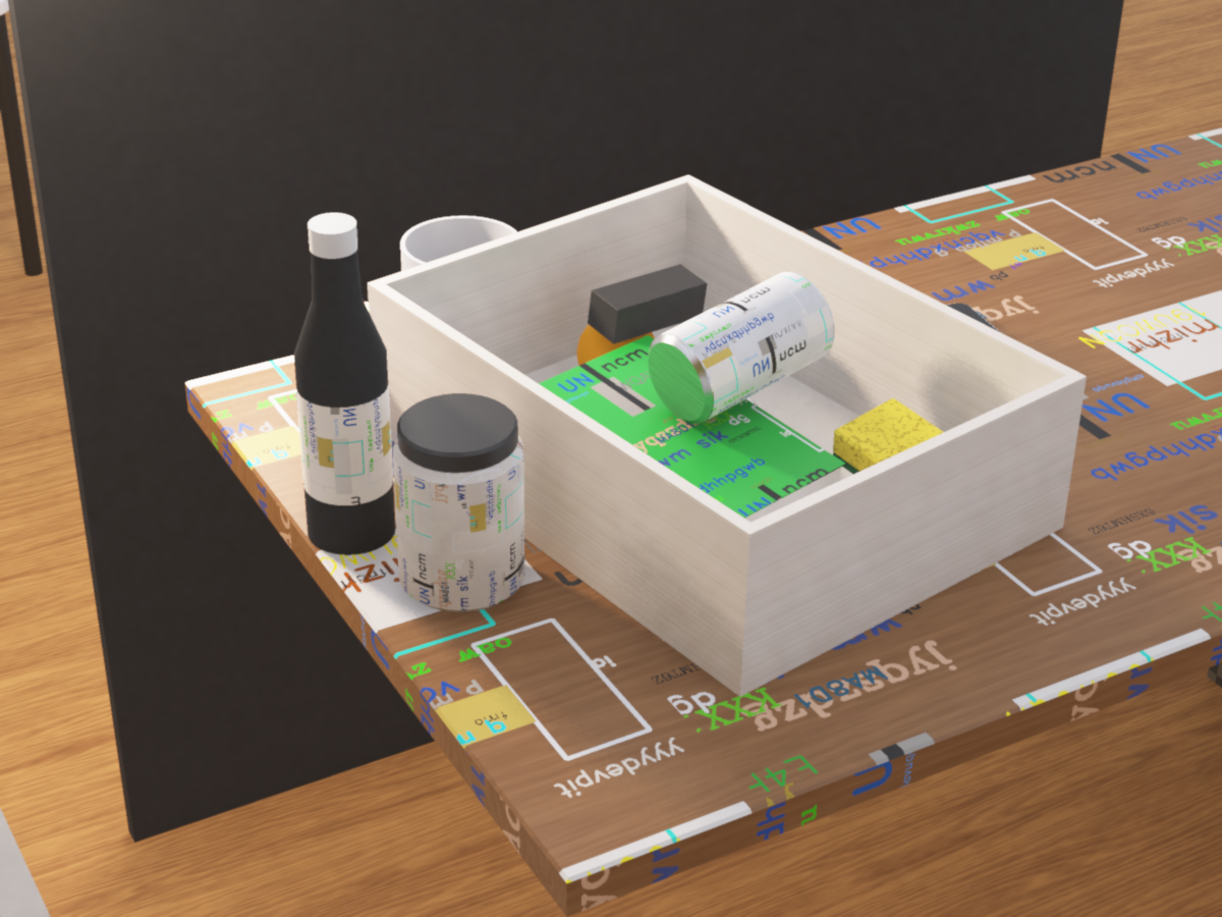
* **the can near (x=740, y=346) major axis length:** 13 cm.
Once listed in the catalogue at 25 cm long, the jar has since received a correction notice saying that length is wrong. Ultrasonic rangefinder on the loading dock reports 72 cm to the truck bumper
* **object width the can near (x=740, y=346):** 6 cm.
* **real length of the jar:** 14 cm.
